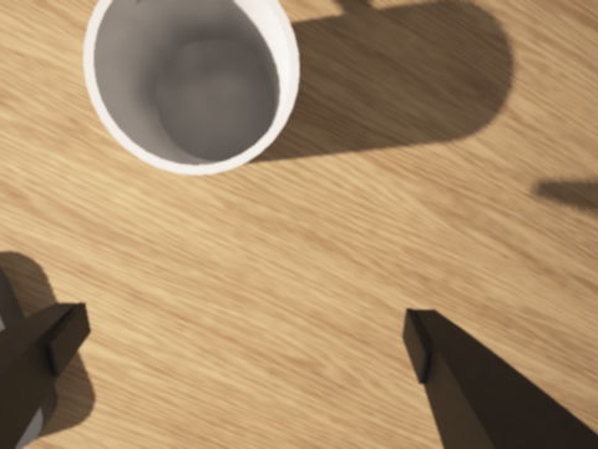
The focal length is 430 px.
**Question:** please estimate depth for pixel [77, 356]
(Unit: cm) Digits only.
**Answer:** 24.5

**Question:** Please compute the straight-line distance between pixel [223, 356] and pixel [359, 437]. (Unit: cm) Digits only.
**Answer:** 10.2

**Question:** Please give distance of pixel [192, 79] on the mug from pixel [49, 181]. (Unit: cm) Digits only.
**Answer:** 9.5

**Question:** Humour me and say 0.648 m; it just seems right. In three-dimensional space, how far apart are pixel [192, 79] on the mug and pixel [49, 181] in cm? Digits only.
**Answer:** 9.5

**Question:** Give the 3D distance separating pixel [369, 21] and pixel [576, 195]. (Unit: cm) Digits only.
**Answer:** 16

